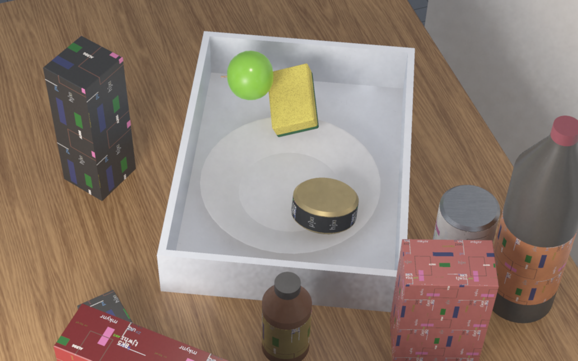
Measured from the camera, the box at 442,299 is 132 cm away.
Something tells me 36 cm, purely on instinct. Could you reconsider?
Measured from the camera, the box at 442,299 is 132 cm away.
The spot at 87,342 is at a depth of 112 cm.
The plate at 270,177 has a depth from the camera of 161 cm.
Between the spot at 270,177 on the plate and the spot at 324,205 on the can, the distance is 13 cm.
